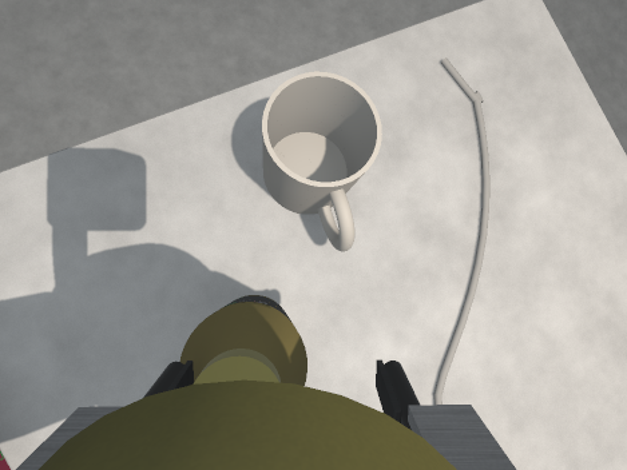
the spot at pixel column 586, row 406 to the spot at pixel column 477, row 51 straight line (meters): 0.328
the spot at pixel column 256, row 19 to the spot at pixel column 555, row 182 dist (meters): 1.261
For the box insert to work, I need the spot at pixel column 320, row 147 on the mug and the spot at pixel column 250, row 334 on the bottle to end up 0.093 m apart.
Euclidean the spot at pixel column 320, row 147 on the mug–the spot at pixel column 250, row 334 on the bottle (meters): 0.188
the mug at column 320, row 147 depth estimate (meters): 0.289
